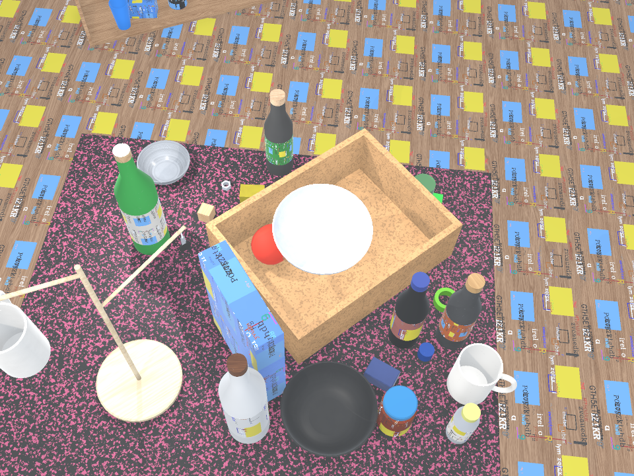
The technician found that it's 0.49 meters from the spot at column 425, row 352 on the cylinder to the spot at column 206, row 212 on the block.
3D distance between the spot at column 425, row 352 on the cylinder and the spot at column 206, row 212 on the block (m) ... 0.49
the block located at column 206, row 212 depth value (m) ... 1.362
